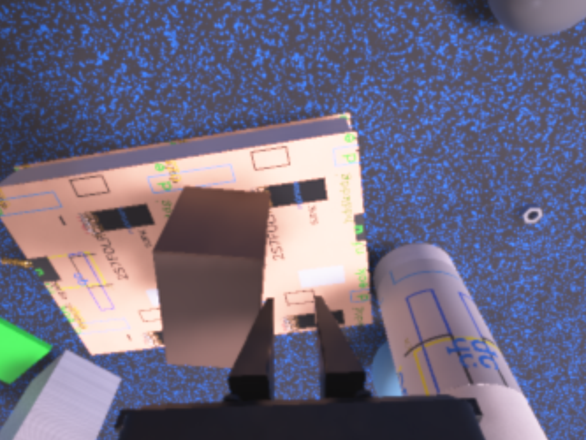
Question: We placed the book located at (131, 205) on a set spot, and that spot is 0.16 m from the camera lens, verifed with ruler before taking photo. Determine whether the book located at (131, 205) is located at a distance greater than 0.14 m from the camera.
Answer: Yep.

